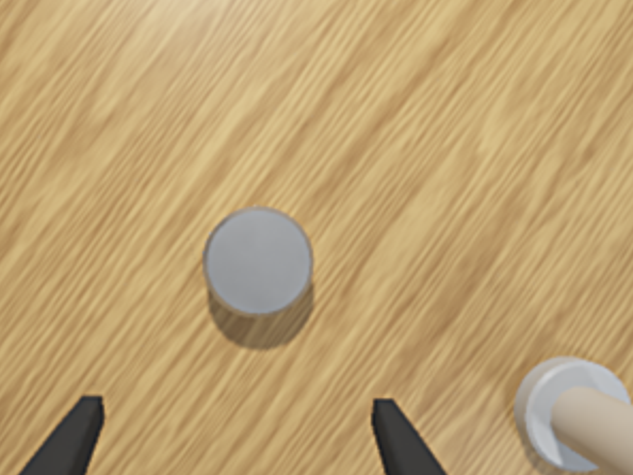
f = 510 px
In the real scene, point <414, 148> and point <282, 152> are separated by 11.1 centimeters, point to point.
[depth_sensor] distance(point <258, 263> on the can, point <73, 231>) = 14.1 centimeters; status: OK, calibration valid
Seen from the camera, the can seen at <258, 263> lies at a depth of 35.1 centimeters.
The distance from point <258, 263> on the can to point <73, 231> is 14.1 centimeters.
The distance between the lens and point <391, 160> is 40.2 centimeters.
